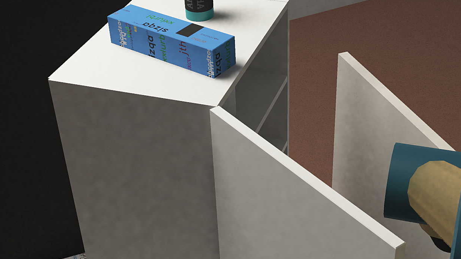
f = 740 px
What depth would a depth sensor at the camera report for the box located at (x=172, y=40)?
96.5 cm
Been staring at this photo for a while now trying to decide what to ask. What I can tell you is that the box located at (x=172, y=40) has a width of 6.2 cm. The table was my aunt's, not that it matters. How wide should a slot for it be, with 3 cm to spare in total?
9.2 cm
